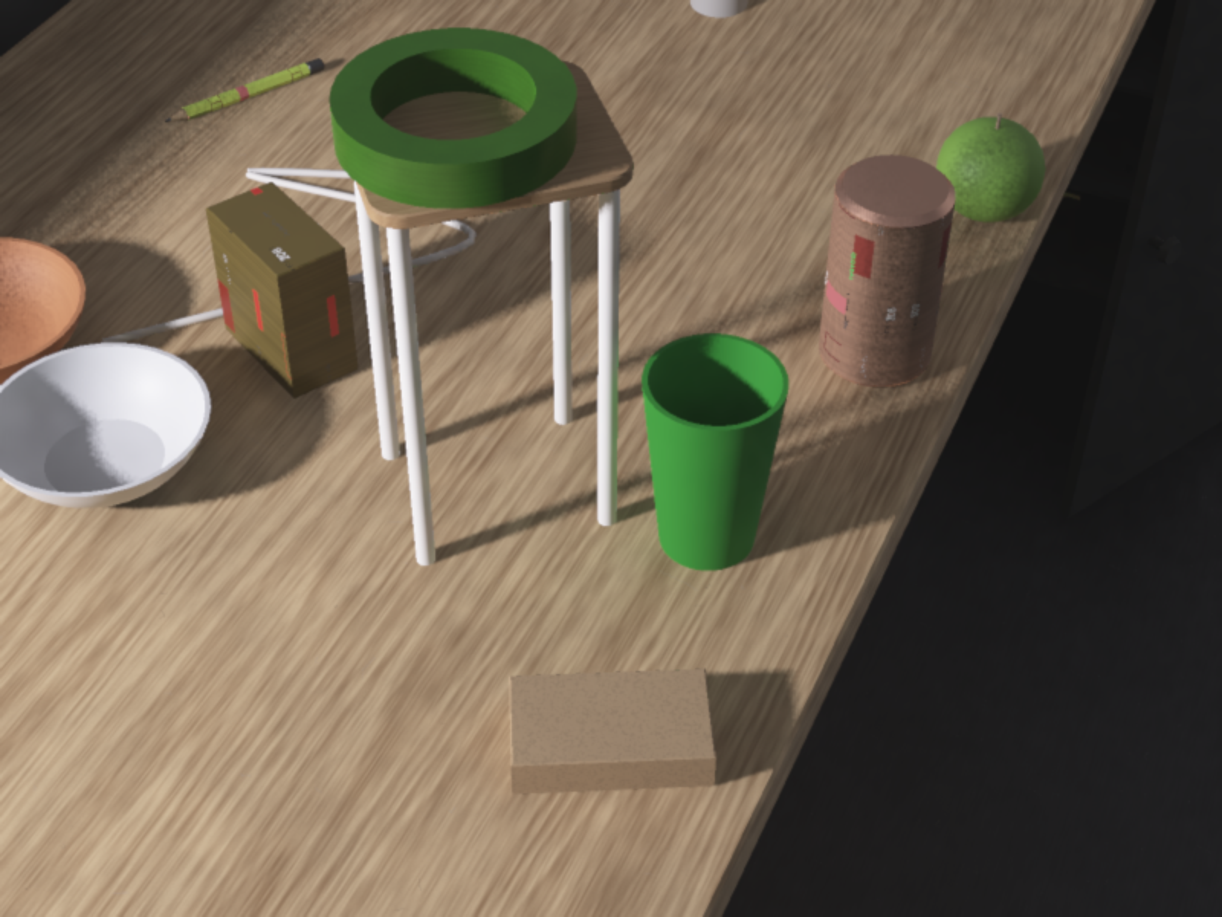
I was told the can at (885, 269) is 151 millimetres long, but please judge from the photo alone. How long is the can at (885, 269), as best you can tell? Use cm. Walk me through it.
Depth ≈ 111.0 cm
Edge pixels: (865, 385), (901, 156)
Apparent span = sqrt((901 - 865)^2 + (385 - 156)^2) = 232 px
Focal length ≈ 1960 px
Actual span = depth * apparent span / focal length = 111.0 * 232 / 1960 = 13.1 cm
